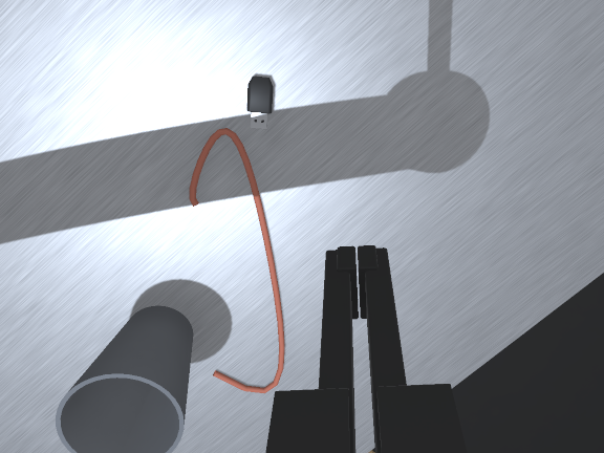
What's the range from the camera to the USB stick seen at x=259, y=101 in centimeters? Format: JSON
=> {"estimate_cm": 35.7}
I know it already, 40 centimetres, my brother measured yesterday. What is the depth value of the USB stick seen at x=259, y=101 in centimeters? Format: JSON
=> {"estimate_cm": 40}
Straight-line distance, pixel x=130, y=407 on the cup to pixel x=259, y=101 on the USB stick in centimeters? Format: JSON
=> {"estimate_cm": 28.2}
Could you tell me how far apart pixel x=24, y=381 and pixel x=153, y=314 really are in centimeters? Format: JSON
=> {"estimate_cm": 15.3}
